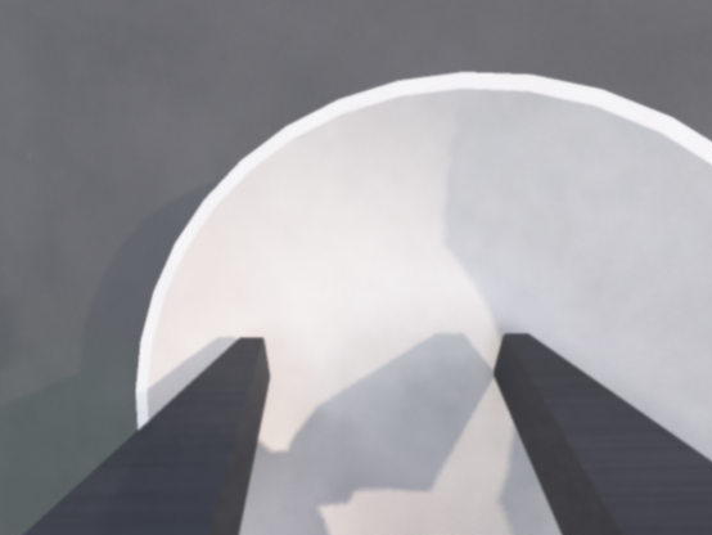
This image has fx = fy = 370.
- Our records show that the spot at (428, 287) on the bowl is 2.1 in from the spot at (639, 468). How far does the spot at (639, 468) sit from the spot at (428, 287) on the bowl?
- 2.1 in
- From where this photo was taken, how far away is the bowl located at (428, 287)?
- about 3.9 in
